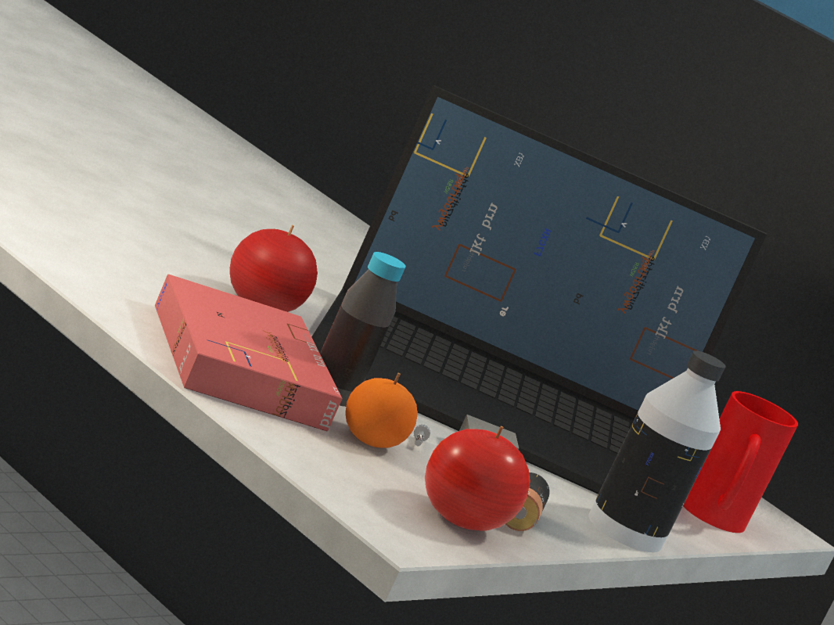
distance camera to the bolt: 6.8 feet
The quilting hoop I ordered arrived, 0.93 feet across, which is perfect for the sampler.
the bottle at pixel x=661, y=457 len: 0.6 feet
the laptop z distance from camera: 7.8 feet
